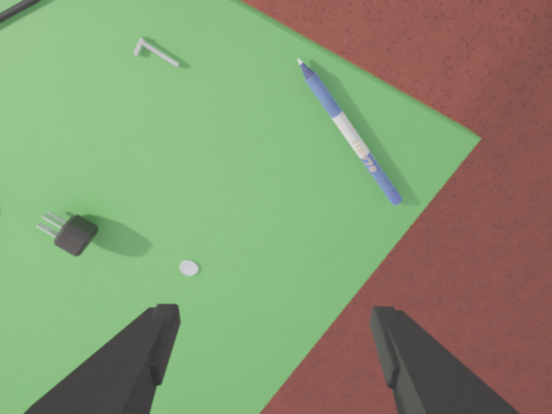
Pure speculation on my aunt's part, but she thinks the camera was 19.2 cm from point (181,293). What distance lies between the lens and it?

Point (181,293) has a depth from the camera of 39.7 cm.

